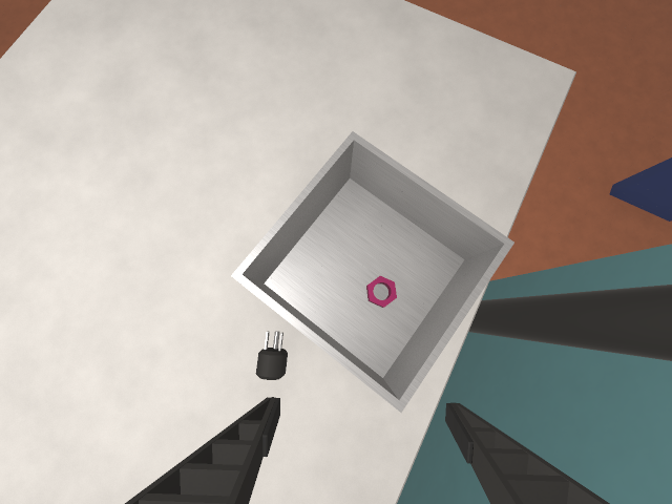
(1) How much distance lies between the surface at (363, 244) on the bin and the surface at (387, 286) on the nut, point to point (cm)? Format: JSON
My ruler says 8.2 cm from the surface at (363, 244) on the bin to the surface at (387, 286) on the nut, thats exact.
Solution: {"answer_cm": 8.2}
